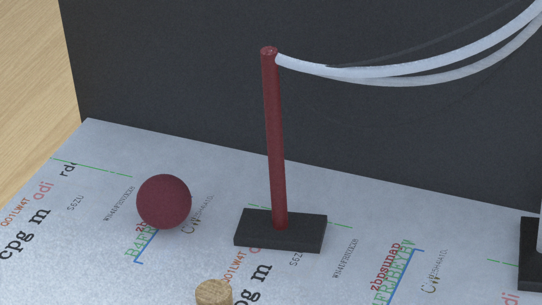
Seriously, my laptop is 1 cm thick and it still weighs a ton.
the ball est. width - 7 cm
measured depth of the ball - 132 cm
